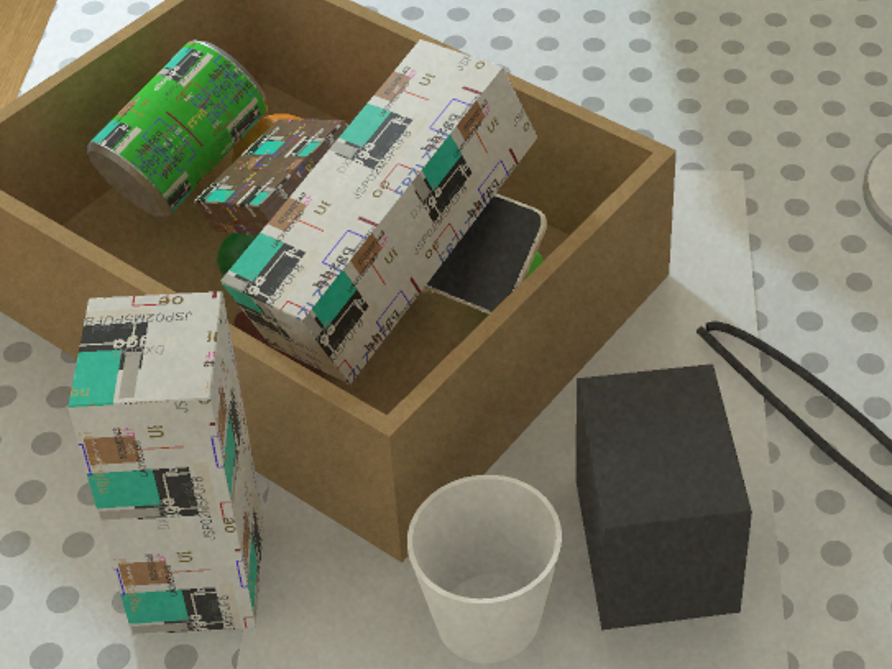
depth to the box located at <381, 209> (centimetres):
105.4
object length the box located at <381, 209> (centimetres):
22.3
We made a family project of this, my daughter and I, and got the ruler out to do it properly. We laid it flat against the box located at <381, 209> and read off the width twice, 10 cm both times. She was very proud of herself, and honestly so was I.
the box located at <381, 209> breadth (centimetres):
10
